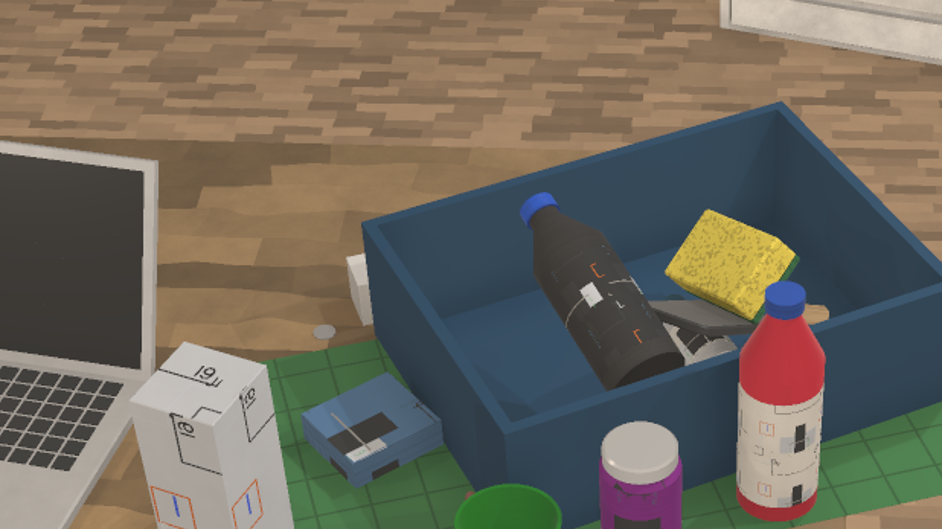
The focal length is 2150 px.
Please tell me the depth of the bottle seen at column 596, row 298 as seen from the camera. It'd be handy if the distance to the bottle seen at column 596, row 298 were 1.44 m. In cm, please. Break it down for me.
Actual size: about 6.3 cm
Opposite edges: (557, 313), (625, 270)
Apparent size = sqrt((625 - 557)^2 + (313 - 270)^2) = 80 px
Depth = focal length * actual size / apparent size = 2150 * 6.3 / 80 = 169.3 cm
